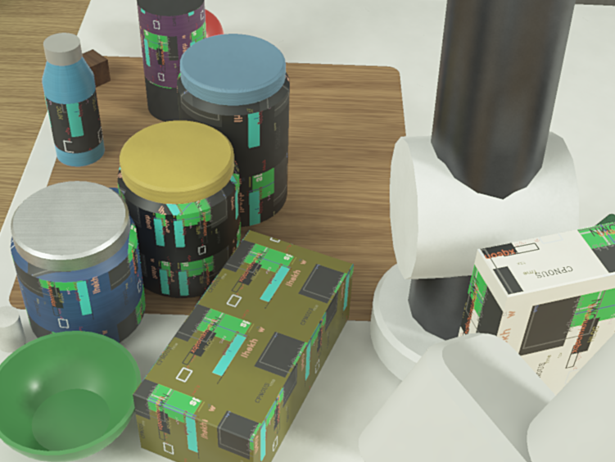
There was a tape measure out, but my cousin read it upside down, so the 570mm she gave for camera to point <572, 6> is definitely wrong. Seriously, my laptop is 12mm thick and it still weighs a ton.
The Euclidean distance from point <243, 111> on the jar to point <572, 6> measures 271mm.
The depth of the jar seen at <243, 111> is 694mm.
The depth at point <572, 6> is 506mm.
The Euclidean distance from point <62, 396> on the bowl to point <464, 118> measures 335mm.
